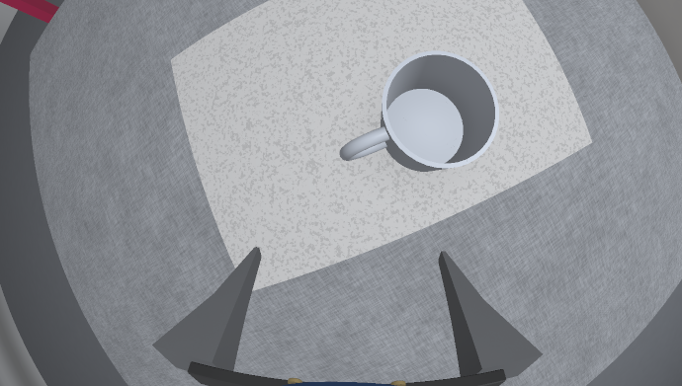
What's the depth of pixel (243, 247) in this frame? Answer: approximately 27.1 cm
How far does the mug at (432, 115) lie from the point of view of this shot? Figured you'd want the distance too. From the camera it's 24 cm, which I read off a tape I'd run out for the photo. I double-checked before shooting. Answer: 24 cm
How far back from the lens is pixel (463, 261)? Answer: approximately 24.7 cm
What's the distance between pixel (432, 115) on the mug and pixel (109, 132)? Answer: approximately 41.1 cm
